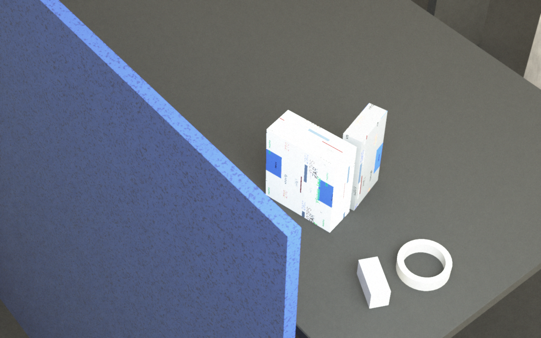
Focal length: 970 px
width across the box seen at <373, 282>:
0.05 metres
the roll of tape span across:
0.1 metres
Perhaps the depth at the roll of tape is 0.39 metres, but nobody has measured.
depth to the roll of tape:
1.71 metres
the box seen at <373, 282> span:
0.09 metres
